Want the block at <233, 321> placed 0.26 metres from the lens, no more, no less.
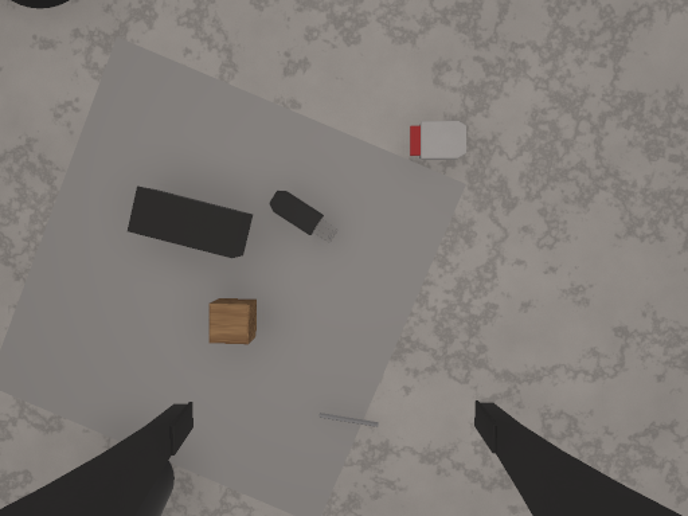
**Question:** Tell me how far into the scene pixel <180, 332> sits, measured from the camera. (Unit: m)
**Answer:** 0.367 metres

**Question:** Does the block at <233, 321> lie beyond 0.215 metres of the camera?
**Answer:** Yes

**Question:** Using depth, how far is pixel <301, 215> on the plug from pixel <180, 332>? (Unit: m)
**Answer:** 0.132 metres

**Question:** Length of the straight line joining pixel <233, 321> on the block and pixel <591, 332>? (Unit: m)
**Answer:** 0.267 metres

